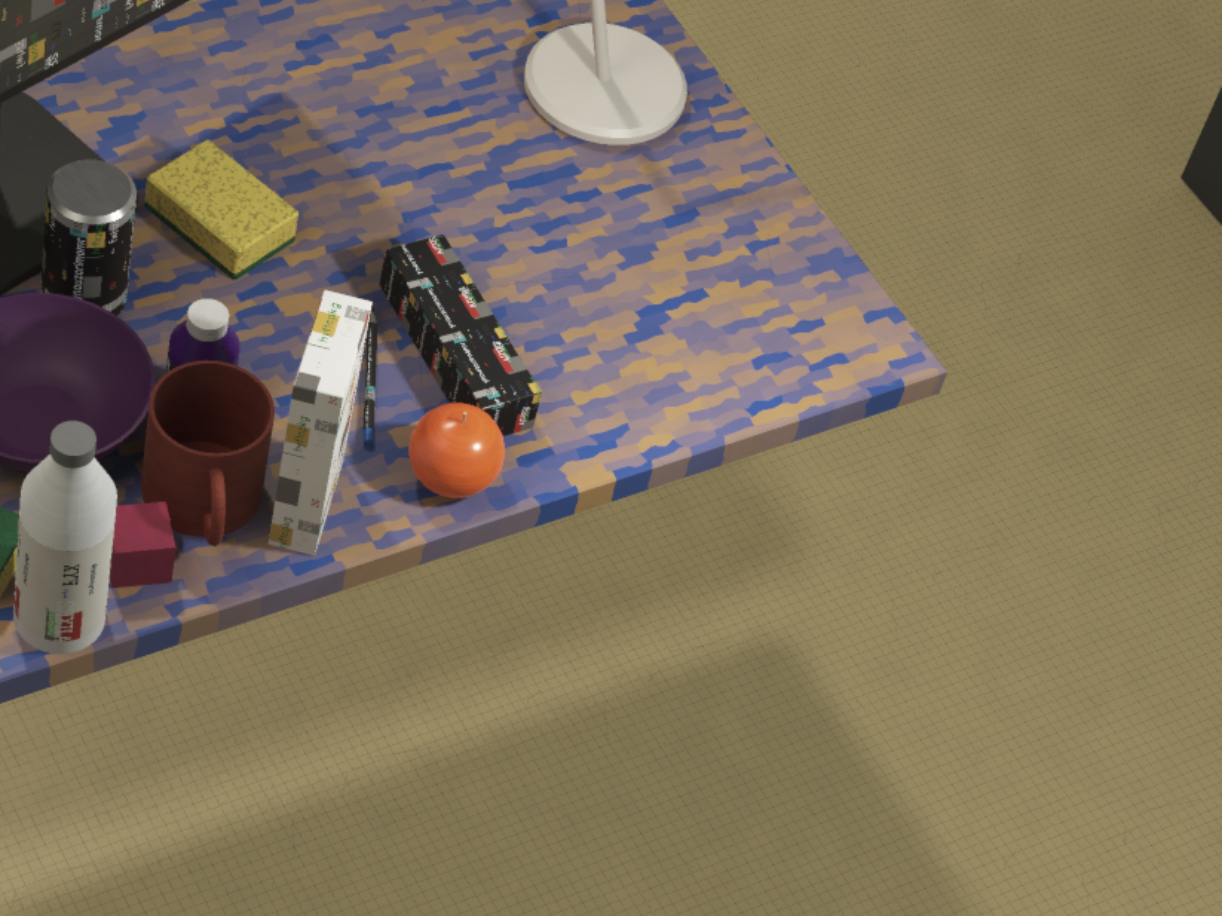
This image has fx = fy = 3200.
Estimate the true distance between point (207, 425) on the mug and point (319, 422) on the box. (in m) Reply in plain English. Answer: It's about 0.17 m.
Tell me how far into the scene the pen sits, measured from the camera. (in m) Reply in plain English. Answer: The pen sits about 2.42 m away.
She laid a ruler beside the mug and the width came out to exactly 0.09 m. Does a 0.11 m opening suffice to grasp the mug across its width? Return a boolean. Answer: True
